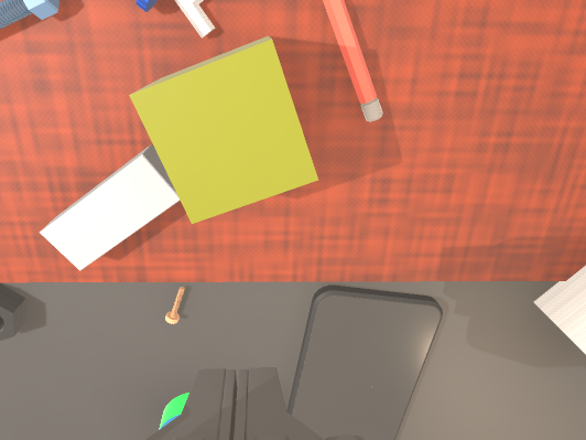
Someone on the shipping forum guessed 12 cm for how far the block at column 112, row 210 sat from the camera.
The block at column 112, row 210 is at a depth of 18 cm.
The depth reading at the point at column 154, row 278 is 22 cm.
